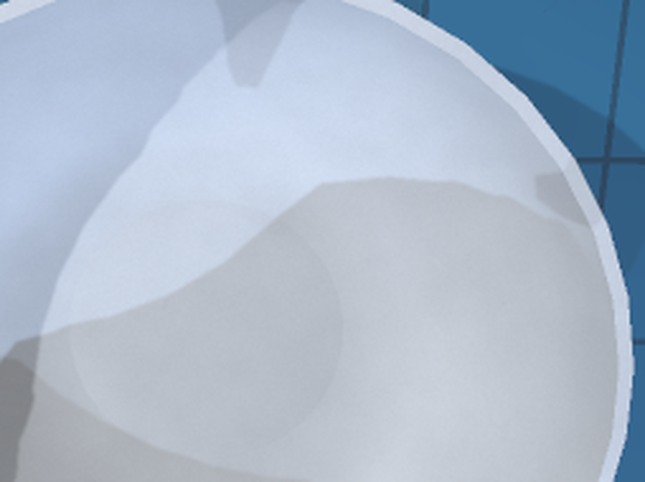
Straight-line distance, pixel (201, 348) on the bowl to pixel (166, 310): 1.4 centimetres.
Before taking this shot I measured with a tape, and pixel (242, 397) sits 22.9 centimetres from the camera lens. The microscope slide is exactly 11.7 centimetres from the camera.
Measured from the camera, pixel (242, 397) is 22.9 centimetres away.
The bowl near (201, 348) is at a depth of 22.5 centimetres.
